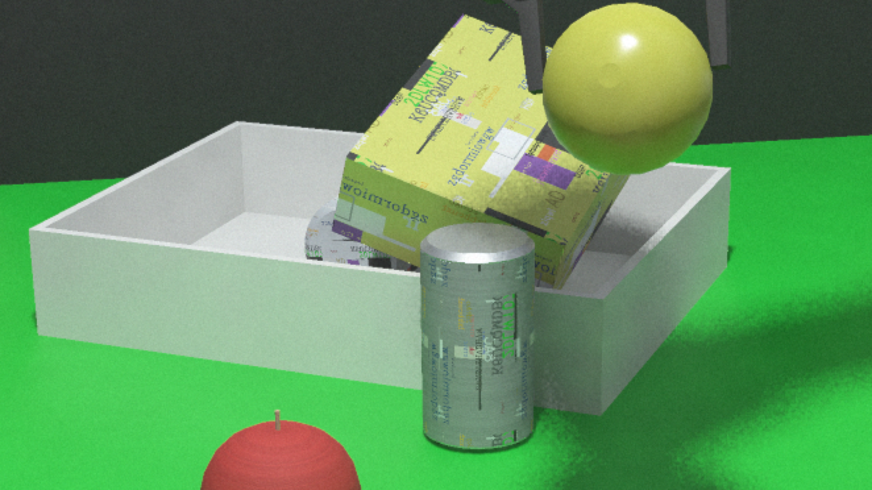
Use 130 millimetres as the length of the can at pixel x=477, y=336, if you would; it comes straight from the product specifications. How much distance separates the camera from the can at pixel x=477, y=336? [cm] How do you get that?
Actual size = 13.0 cm (as stated)
Opposite edges: (477, 223), (477, 452)
Apparent size = 452 − 223 = 229 px
Focal length ≈ 2040 px
Distance from the camera = focal length × actual size / apparent size = 2040 × 13.0 / 229 = 115.8 cm
